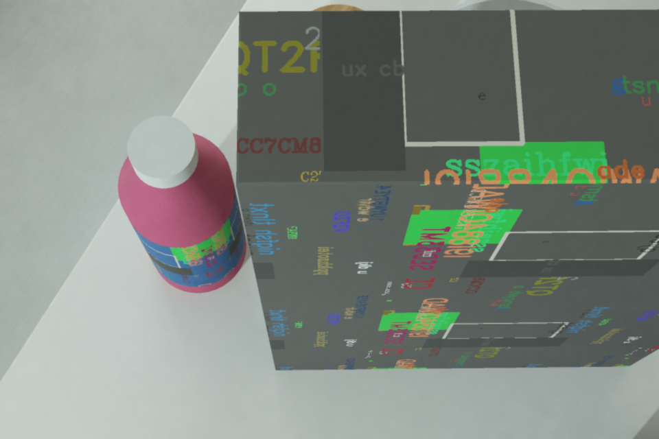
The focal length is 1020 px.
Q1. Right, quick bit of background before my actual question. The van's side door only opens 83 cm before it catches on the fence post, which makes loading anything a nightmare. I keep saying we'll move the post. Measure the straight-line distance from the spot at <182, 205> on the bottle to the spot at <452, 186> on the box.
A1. Going straight from the spot at <182, 205> on the bottle to the spot at <452, 186> on the box covers 21.1 cm.

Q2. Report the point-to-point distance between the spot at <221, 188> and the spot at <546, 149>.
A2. As the crow flies, the spot at <221, 188> to the spot at <546, 149> is 22.7 cm.

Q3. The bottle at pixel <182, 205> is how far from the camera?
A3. In camera coordinates, the bottle at pixel <182, 205> has a depth of 47.2 cm.

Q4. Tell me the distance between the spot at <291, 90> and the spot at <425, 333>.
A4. Between the spot at <291, 90> and the spot at <425, 333>, the distance is 21.8 cm.

